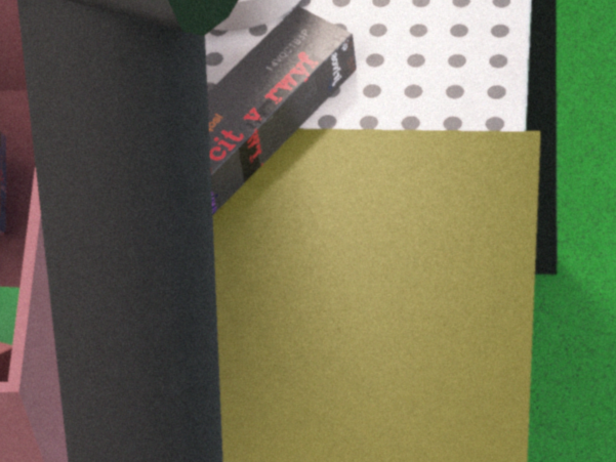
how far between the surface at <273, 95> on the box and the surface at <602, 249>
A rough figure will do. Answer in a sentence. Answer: I'd say 90 cm.
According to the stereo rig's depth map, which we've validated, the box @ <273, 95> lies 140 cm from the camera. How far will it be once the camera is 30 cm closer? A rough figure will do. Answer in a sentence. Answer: It works out to 110 cm.
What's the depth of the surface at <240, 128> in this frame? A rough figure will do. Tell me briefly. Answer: 139 cm from the camera.
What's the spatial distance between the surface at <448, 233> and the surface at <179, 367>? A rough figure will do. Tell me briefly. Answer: 57 cm
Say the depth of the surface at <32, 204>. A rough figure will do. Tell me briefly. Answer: 113 cm.
